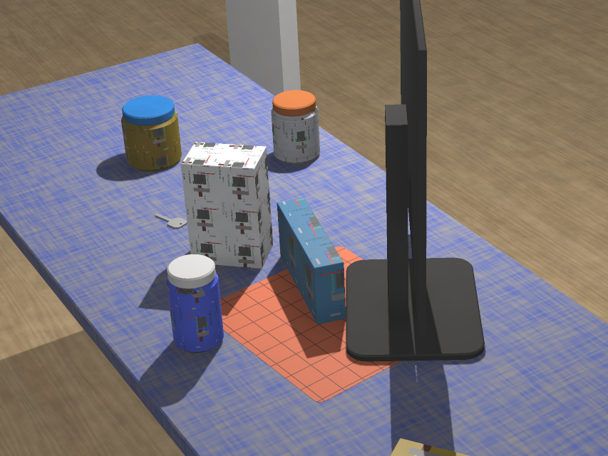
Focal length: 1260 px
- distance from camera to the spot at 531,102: 4.11 m.
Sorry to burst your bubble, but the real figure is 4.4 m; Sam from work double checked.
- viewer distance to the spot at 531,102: 4.4 m.
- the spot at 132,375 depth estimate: 1.65 m.
